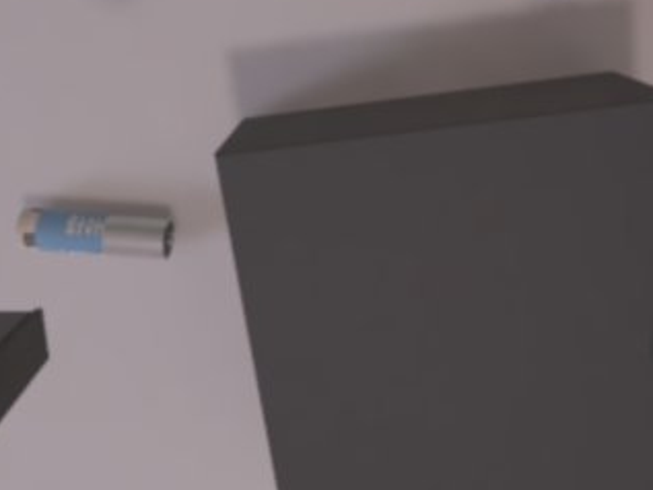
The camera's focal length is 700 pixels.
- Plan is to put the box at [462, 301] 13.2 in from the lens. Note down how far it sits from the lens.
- Approximately 7.7 in
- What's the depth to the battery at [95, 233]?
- Approximately 9.2 in
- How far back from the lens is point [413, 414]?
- Approximately 8.3 in
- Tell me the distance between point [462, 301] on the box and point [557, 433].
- Approximately 2 in
